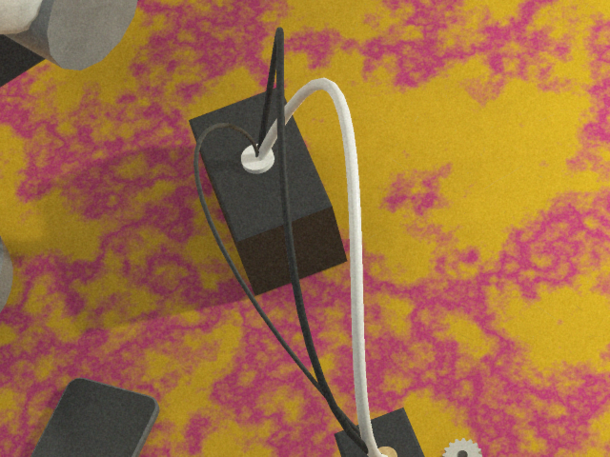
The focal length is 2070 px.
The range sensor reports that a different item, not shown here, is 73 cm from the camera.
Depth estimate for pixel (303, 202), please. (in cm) Approximately 155 cm.
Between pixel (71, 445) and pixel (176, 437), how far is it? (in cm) Around 8 cm.
